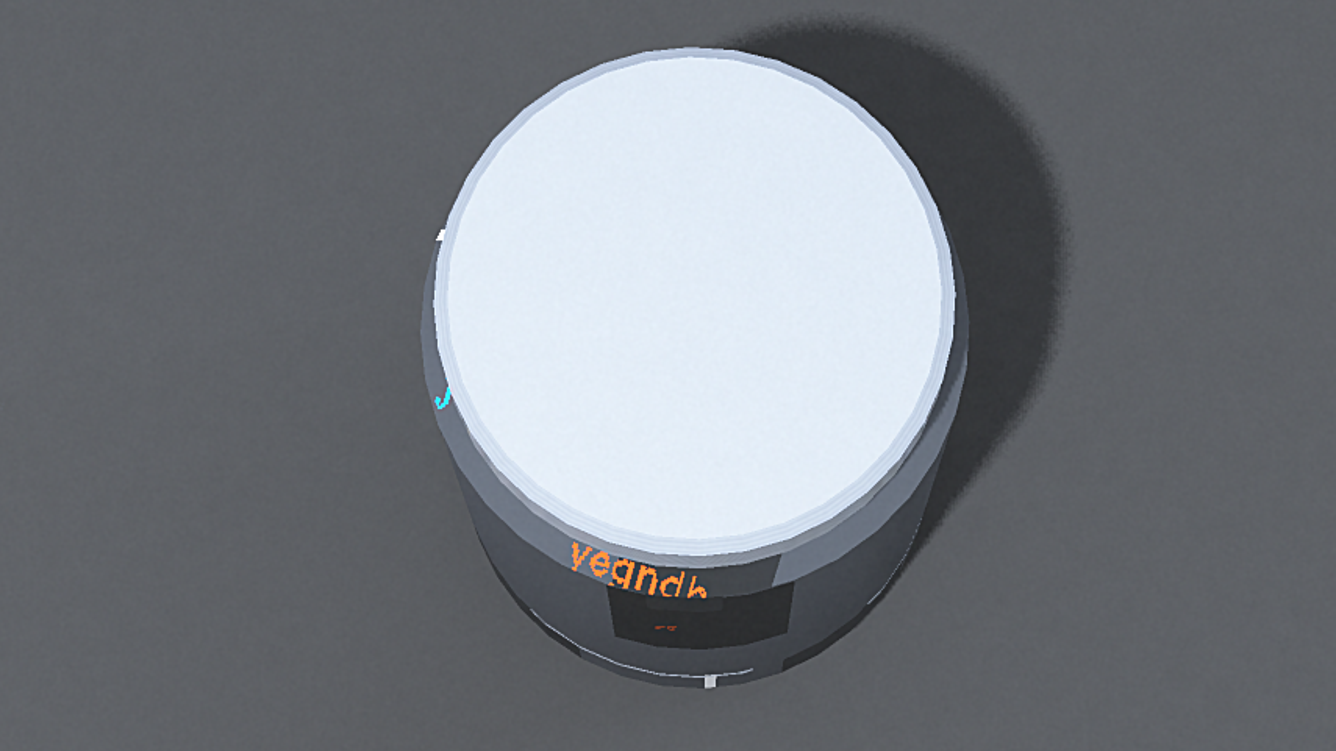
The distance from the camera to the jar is 53 centimeters.
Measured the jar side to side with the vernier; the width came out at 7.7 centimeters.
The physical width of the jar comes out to 7.7 centimeters.
